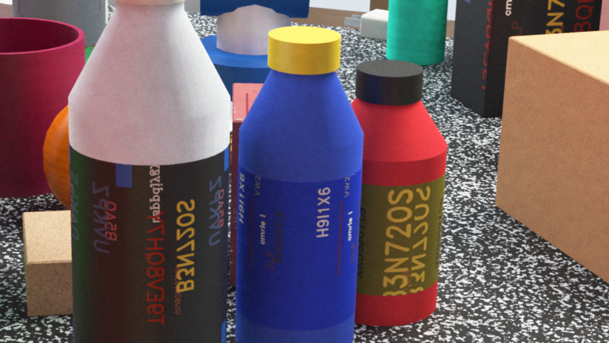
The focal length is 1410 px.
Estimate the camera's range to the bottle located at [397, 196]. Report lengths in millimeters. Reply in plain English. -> The bottle located at [397, 196] sits about 618 mm away.
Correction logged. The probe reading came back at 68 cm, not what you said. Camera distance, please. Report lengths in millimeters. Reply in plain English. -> Based on your figure, 680 mm.
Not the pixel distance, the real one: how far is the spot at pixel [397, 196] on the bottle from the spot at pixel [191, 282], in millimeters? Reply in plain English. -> It comes to 129 mm.
